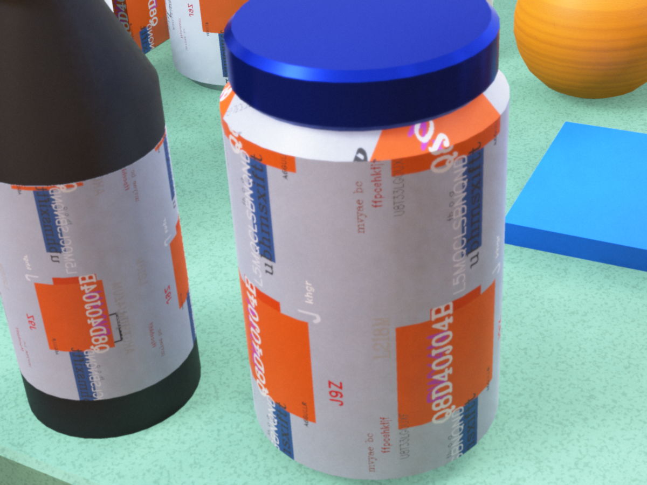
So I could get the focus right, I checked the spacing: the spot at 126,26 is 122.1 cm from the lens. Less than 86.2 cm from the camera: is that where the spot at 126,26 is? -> Nope.
